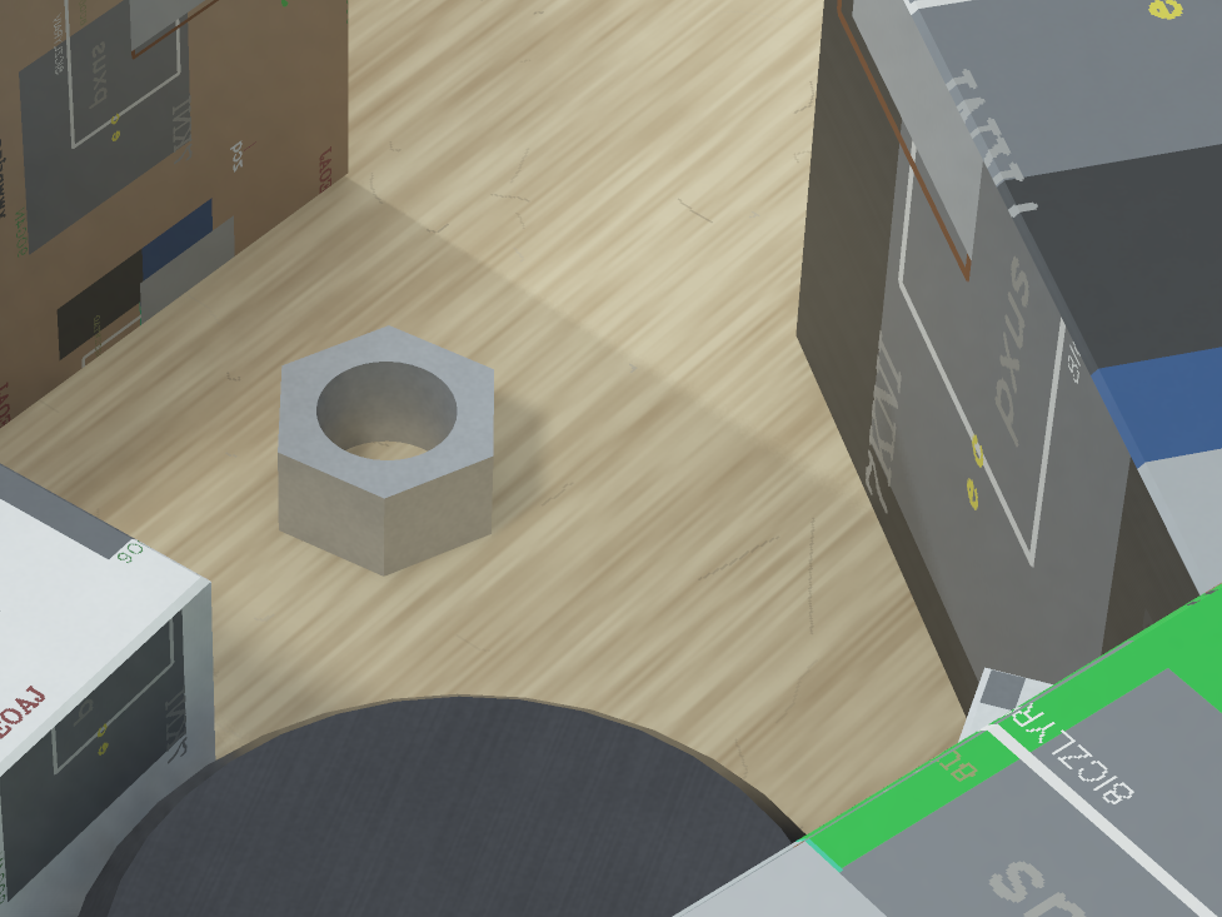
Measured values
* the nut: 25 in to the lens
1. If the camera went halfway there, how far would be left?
12.5 in
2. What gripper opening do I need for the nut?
approximately 1 in
